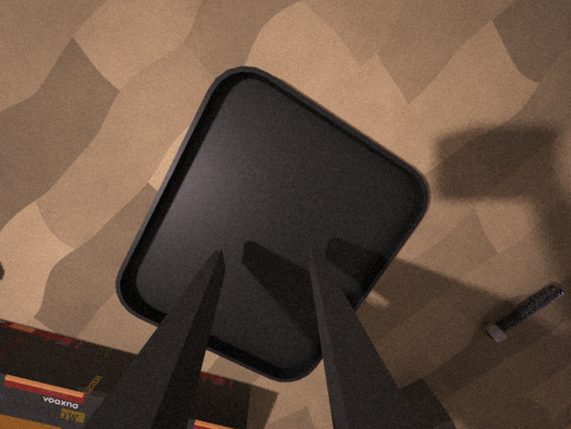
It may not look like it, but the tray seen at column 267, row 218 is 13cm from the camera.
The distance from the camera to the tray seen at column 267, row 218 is 13cm.
